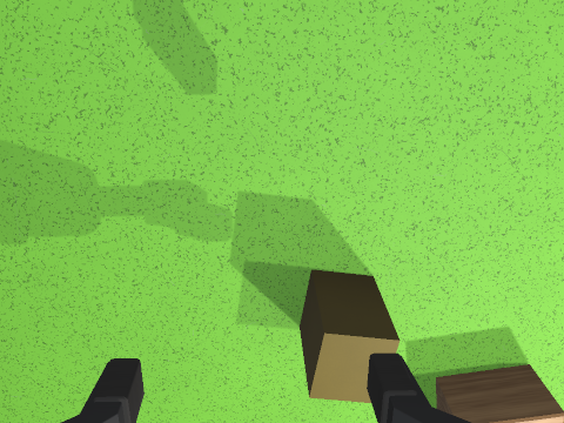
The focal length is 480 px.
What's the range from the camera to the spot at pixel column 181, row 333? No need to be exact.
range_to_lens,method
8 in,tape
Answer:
8 in
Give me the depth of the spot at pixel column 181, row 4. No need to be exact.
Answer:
6 in
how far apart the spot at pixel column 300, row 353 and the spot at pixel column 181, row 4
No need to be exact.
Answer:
6 in
